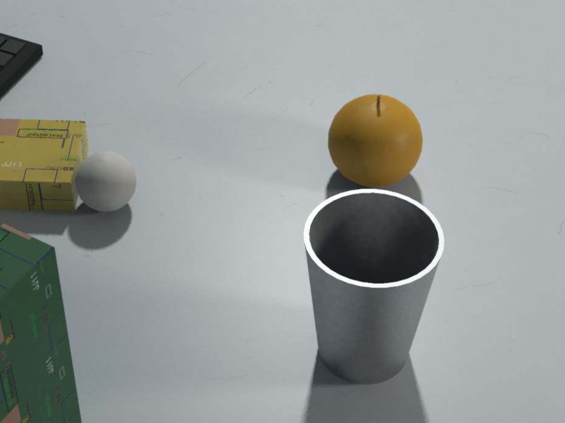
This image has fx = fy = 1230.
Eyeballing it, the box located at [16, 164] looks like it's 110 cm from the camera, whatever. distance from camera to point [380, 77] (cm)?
Along the camera's viewing axis, point [380, 77] is 104.6 cm out.
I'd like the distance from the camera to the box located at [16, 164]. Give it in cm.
The box located at [16, 164] has a depth from the camera of 91.3 cm.
